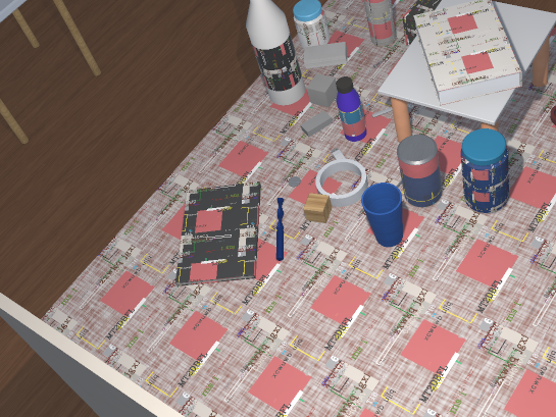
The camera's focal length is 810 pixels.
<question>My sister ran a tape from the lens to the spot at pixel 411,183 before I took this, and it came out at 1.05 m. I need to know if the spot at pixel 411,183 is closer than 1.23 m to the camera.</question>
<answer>yep</answer>
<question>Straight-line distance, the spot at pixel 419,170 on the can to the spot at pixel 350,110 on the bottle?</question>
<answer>around 0.16 m</answer>
